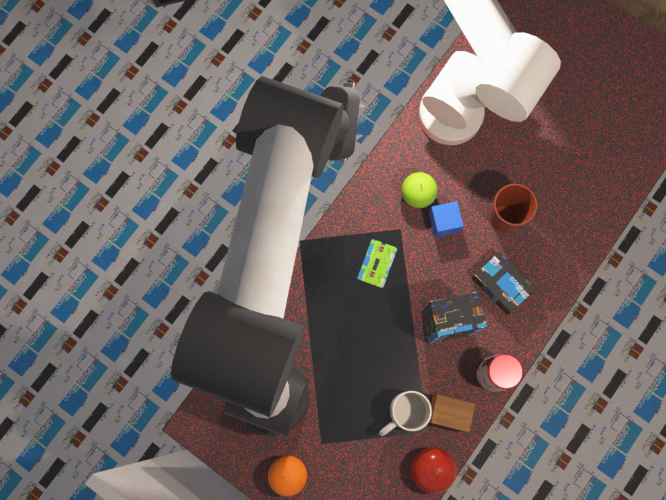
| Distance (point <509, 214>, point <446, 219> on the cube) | 0.14 m |
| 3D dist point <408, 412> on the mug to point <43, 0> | 1.67 m |
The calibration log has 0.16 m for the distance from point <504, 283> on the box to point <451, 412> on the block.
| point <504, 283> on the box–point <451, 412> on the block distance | 0.16 m |
